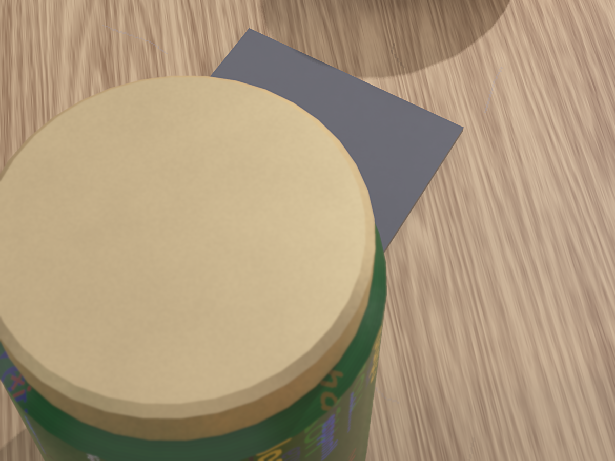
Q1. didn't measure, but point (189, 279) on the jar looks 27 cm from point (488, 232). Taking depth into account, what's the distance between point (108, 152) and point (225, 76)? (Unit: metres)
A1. approx. 0.165m

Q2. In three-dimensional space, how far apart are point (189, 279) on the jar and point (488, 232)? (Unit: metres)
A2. approx. 0.167m

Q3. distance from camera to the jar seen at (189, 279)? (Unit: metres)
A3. approx. 0.225m

